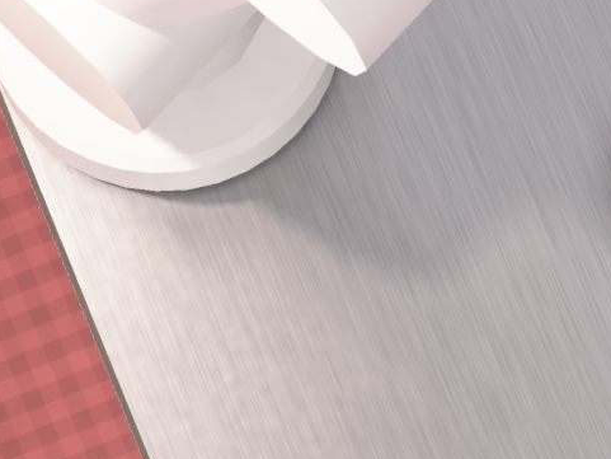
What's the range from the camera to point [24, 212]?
279 cm
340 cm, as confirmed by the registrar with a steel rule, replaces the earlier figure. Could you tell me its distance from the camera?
340 cm
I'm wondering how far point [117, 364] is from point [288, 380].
7 cm
